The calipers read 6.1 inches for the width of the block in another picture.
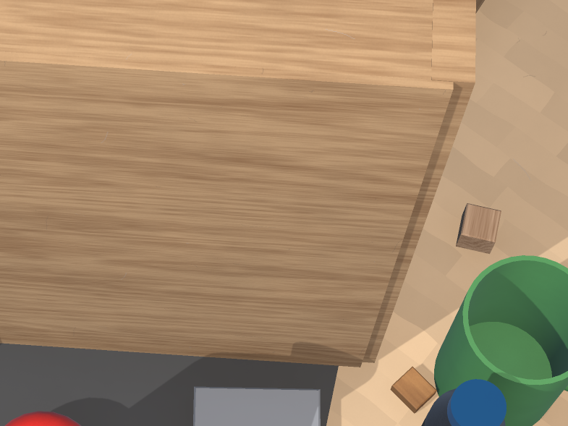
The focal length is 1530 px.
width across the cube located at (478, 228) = 0.9 inches
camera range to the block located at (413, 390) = 37.4 inches
